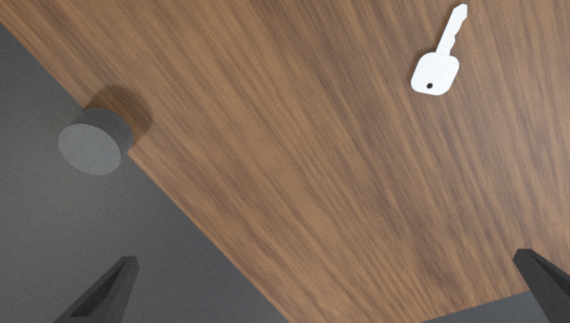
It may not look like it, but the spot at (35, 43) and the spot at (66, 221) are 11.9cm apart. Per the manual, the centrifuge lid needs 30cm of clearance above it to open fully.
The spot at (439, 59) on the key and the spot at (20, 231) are 28cm apart.
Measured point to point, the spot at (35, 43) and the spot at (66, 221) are 11.9cm apart.
